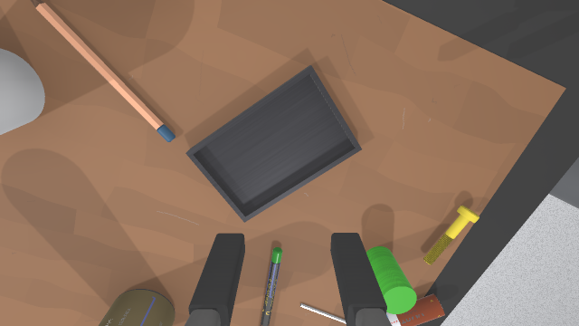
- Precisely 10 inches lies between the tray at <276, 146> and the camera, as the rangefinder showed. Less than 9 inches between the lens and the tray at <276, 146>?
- No
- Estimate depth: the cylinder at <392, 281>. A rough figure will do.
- The distance from the camera to the cylinder at <392, 281> is 10 inches.
